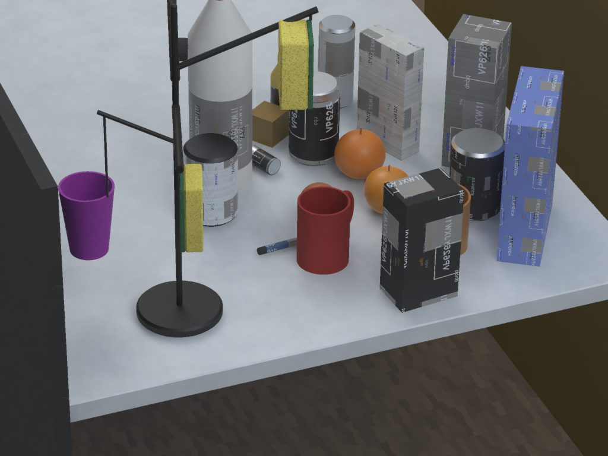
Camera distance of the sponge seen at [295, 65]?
9 feet.
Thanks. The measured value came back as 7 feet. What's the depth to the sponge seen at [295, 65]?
7 feet.
